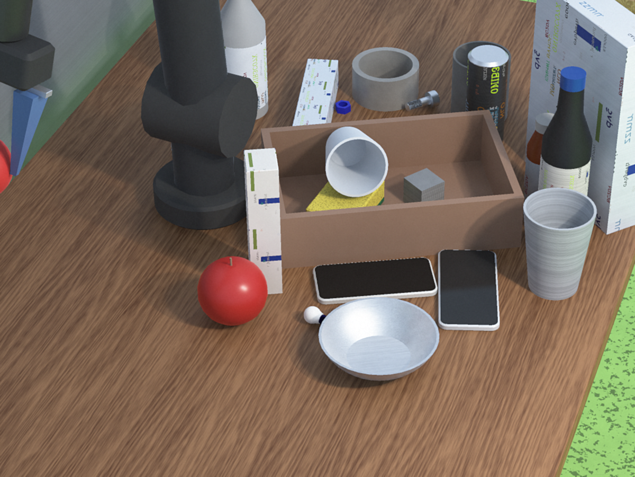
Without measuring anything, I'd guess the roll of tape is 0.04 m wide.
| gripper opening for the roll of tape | 0.09 m |
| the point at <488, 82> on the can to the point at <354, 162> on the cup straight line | 0.21 m |
